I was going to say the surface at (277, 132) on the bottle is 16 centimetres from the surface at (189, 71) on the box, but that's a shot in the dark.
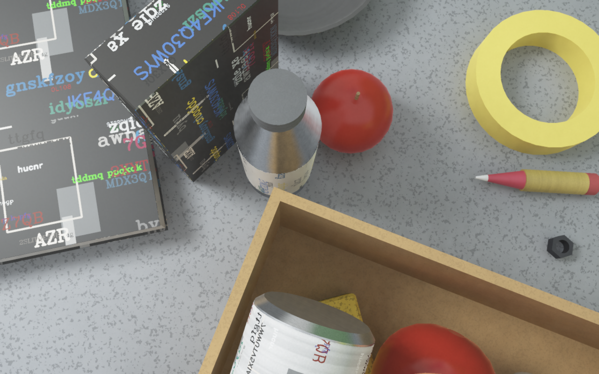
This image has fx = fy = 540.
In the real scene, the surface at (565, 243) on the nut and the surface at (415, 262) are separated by 16 centimetres, point to point.
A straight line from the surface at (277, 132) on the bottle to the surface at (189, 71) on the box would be 5 centimetres long.
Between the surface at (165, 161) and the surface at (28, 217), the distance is 11 centimetres.
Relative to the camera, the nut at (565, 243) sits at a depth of 42 centimetres.
